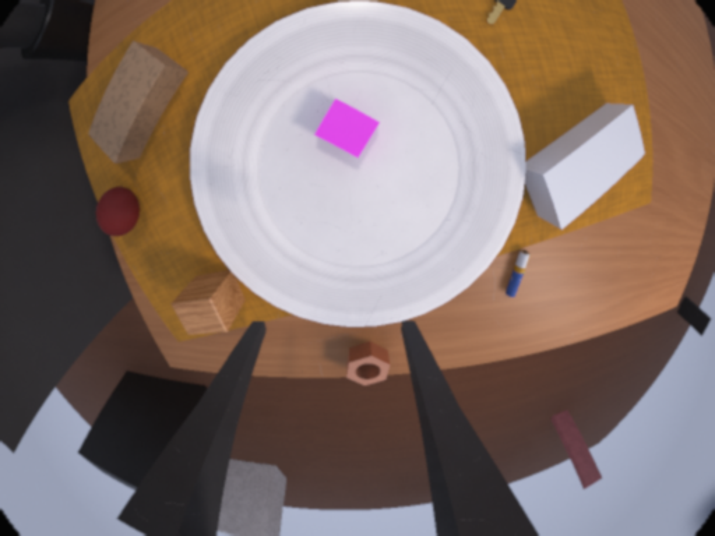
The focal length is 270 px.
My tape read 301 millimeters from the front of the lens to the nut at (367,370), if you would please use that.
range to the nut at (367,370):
301 millimeters
